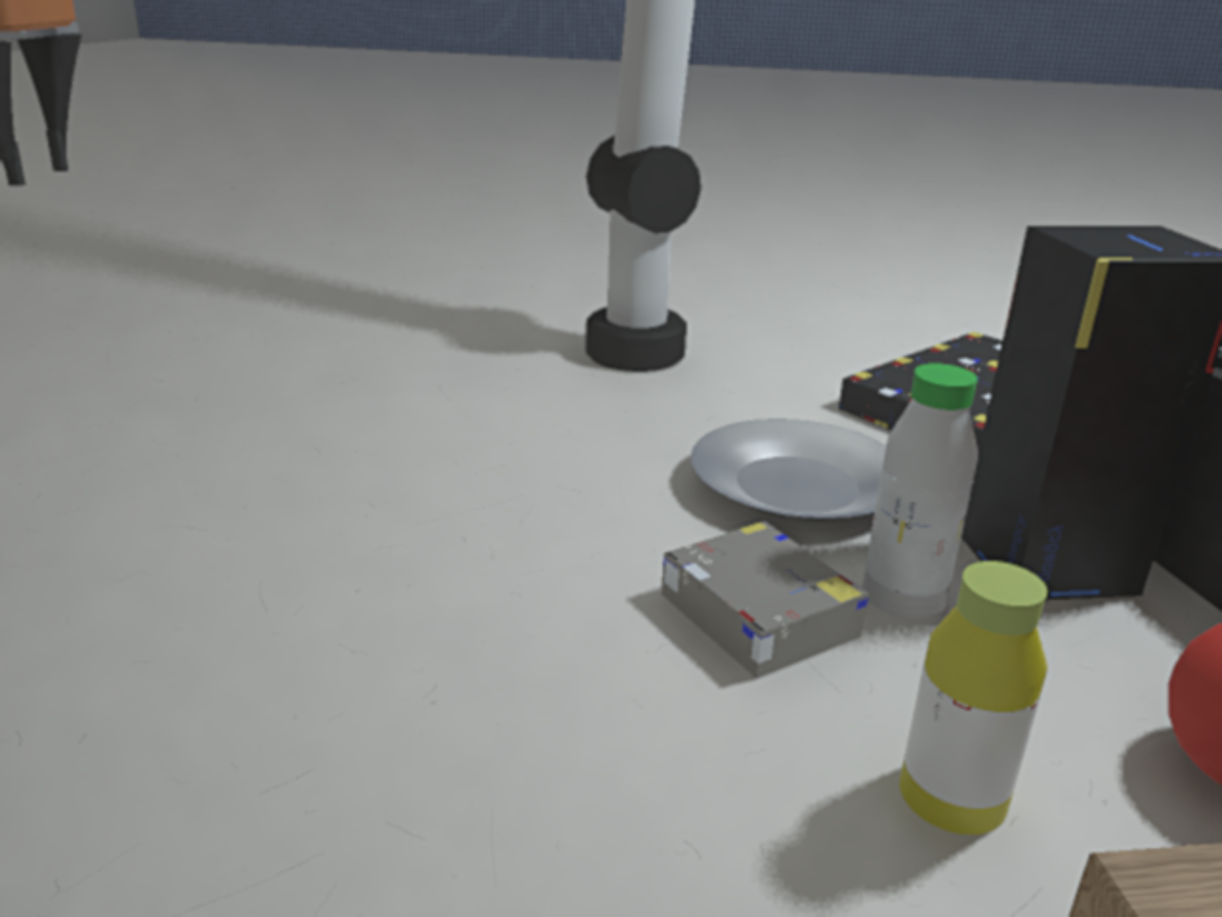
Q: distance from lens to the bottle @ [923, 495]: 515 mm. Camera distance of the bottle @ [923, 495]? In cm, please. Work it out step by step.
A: Distance = 51.5 cm (as stated)
So the depth is 51.5 cm.
